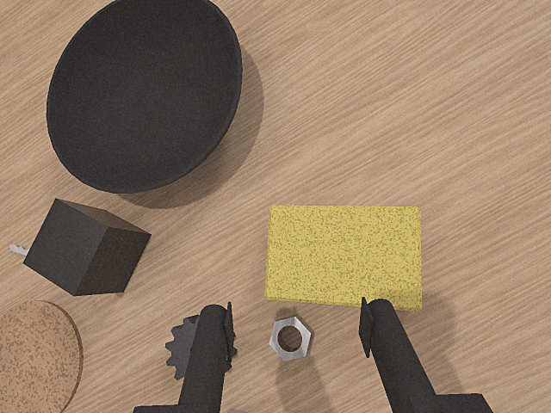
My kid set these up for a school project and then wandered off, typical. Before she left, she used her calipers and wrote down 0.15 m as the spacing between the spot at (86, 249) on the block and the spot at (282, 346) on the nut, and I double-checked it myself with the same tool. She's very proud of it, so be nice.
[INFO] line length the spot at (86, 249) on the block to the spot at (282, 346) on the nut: 0.15 m
